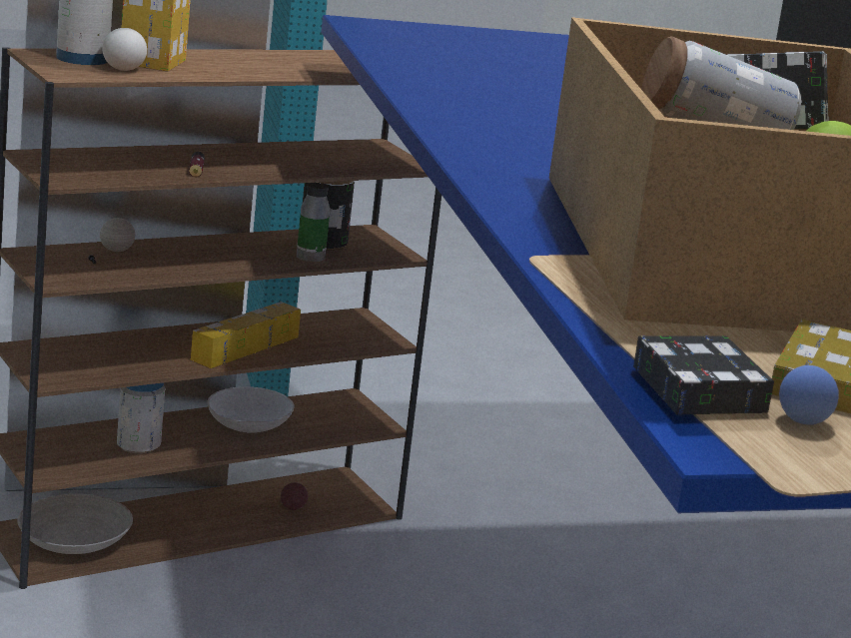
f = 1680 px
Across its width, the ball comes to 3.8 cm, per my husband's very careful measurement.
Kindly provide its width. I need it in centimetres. 3.8 cm
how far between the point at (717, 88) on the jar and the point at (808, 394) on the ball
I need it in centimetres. ~35.3 cm
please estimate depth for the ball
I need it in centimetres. ~109.7 cm
